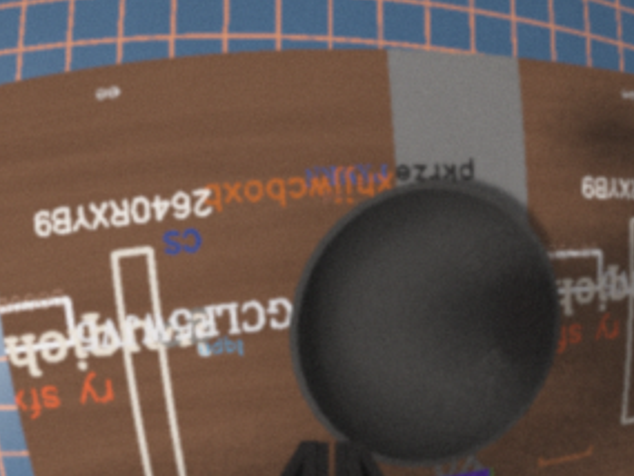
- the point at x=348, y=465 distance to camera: 9 cm.
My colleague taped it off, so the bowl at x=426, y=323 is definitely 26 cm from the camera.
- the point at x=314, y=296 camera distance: 24 cm.
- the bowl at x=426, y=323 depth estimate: 26 cm.
